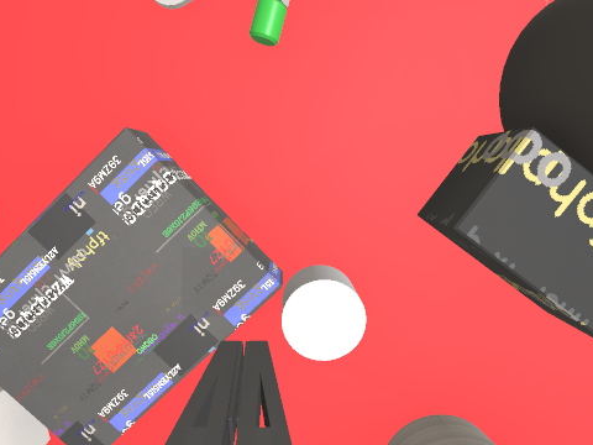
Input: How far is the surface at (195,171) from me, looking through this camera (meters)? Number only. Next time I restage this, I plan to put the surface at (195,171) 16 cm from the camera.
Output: 0.152
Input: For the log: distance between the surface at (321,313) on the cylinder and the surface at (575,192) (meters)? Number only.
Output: 0.088
